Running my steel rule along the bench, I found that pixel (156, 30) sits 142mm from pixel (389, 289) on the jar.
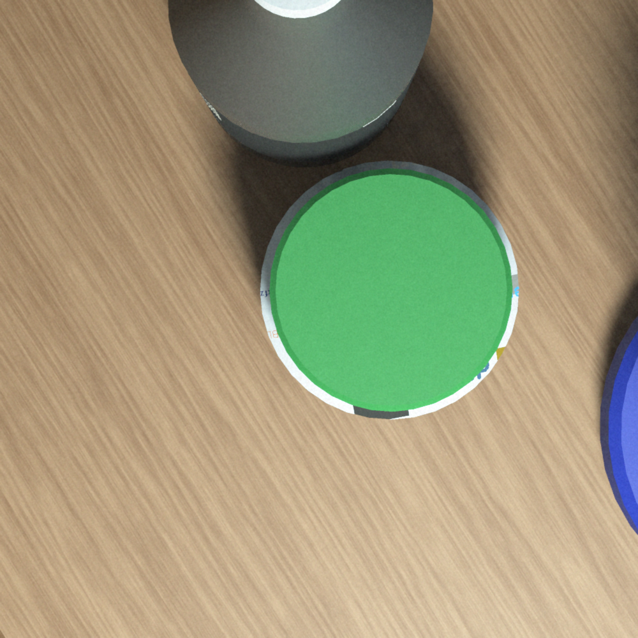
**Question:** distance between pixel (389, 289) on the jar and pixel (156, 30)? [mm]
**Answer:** 142mm.

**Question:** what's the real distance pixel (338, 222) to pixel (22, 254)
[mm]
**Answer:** Roughly 135mm.

